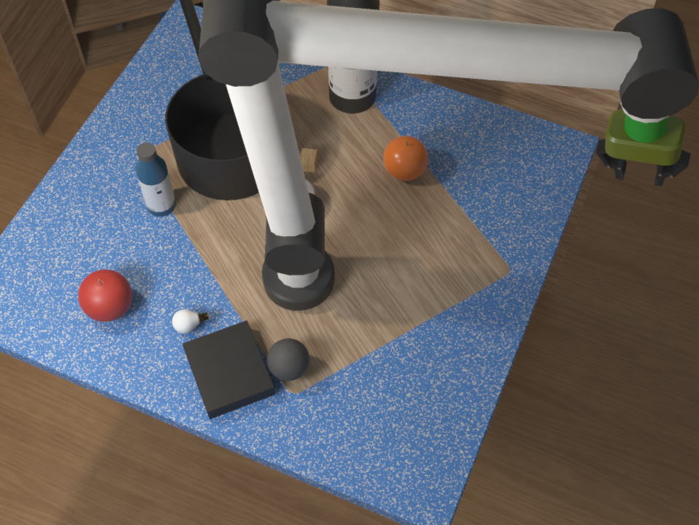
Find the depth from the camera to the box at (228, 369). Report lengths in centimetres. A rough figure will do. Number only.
151
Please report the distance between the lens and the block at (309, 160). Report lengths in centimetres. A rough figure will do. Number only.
172
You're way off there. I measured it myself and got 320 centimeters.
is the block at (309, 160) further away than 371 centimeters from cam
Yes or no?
No.
